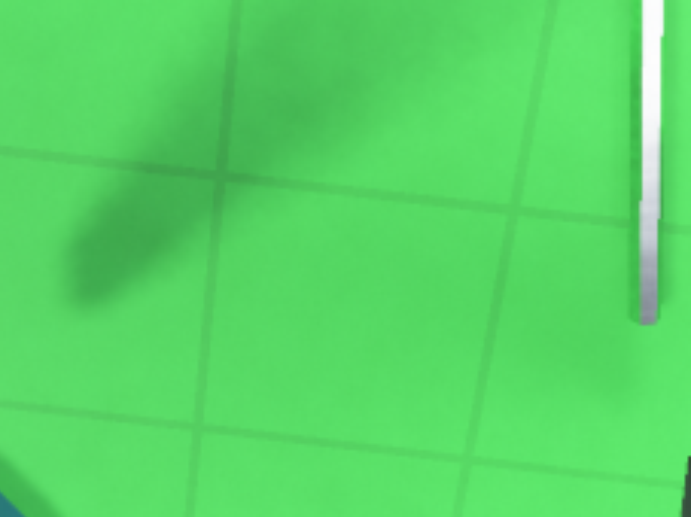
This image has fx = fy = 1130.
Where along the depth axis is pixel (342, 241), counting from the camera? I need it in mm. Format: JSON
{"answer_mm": 120}
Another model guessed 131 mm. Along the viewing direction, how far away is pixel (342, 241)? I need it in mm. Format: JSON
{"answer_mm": 120}
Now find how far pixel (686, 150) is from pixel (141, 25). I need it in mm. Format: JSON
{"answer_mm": 56}
